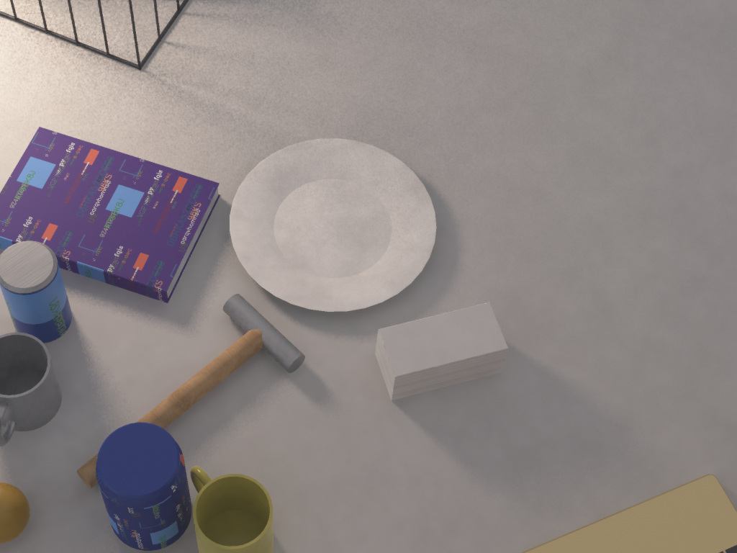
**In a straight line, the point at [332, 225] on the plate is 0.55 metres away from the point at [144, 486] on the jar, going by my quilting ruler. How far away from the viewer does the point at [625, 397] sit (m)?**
The depth is 1.84 metres.

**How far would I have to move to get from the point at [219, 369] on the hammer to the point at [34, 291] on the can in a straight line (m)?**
It comes to 0.26 metres.

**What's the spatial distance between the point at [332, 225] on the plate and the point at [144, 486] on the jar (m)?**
You said it's 0.55 metres.

